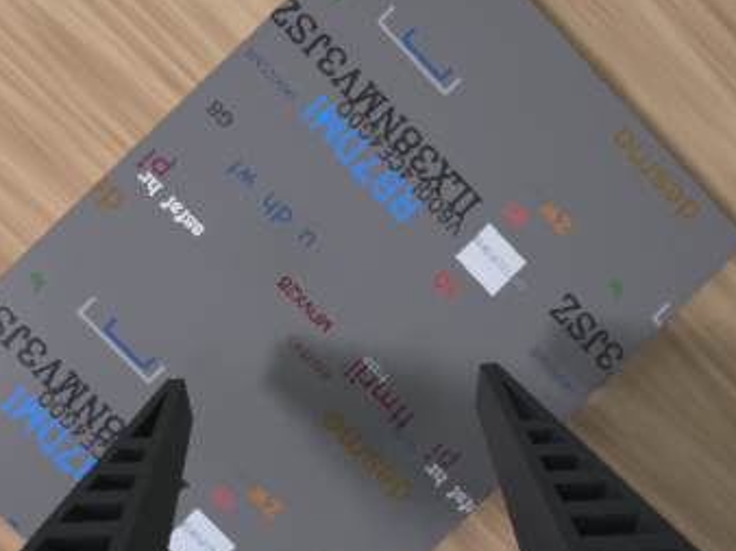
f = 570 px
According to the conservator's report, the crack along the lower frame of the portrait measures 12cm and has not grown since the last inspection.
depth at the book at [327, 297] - 15cm
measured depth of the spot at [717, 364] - 18cm
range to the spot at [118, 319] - 15cm
